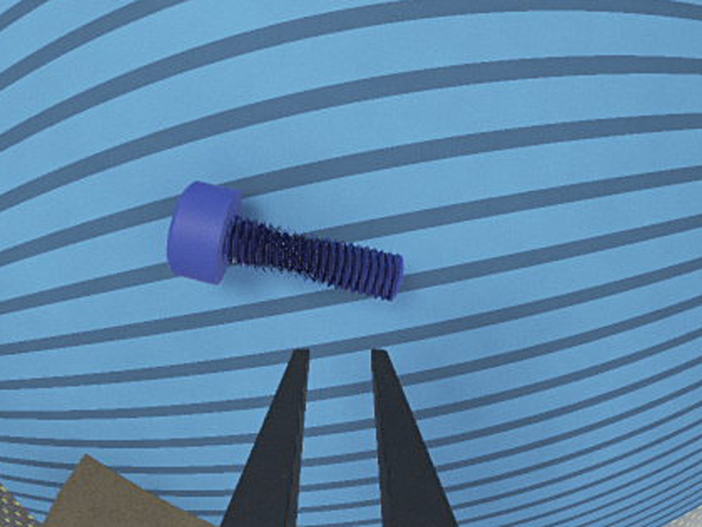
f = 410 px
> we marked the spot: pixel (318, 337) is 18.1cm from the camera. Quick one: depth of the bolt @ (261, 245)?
Around 13.7cm.
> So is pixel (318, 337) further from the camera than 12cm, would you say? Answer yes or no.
Yes.
